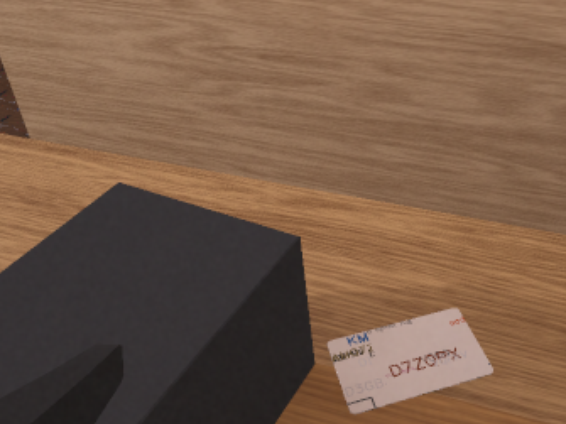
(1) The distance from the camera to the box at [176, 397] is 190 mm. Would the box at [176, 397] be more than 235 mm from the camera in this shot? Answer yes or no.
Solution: no
